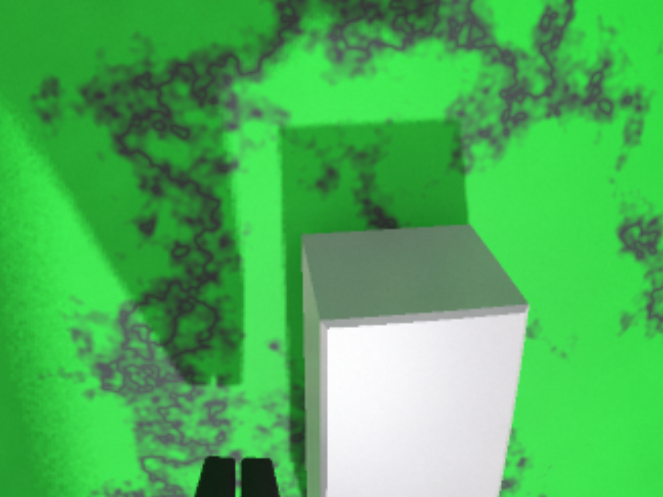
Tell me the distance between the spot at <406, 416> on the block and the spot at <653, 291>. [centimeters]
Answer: 7 cm
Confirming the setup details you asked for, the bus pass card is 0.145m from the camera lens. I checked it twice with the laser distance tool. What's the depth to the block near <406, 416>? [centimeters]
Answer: 11.3 cm
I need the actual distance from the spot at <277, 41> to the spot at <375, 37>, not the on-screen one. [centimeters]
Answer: 1.6 cm
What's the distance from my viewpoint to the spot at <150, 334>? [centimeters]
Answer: 13.9 cm
